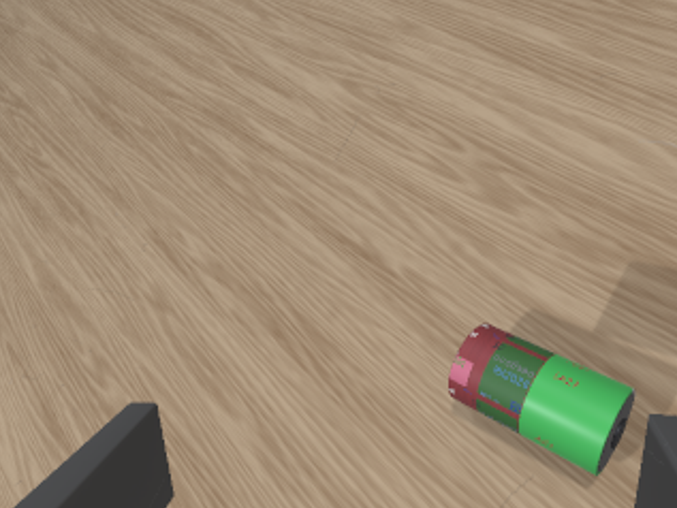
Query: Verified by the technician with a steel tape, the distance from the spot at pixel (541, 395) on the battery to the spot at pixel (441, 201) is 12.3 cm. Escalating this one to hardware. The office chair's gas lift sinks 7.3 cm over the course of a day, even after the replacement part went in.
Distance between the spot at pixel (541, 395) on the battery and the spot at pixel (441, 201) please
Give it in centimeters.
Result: Straight line: 12.3 cm.
